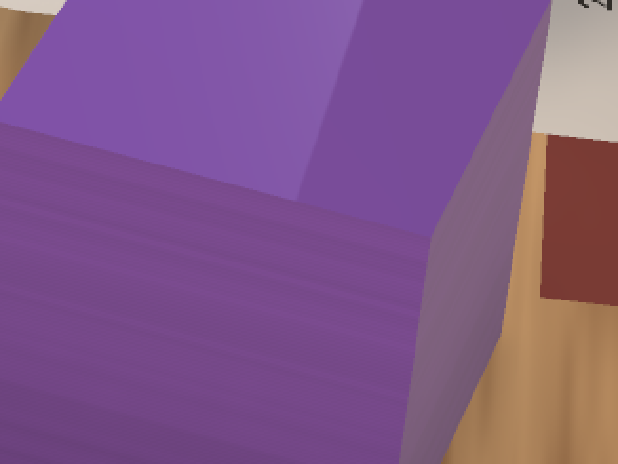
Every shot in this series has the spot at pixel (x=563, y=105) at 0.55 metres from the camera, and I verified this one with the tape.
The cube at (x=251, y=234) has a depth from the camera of 0.461 metres.
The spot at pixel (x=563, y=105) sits 0.55 metres from the camera.
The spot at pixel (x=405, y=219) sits 0.456 metres from the camera.
